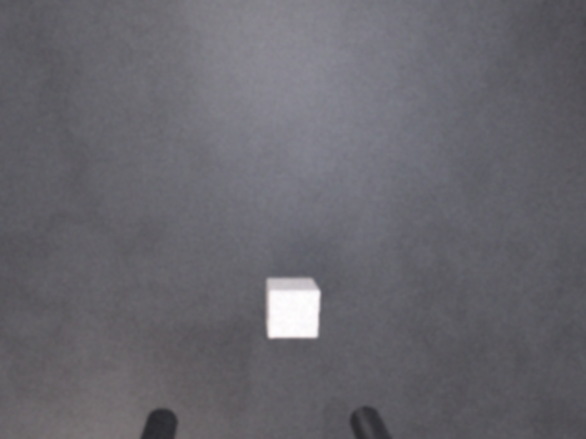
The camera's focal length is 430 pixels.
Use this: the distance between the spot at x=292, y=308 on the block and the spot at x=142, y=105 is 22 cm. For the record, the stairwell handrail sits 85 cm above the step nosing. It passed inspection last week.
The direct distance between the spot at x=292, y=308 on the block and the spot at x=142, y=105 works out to 22 cm.
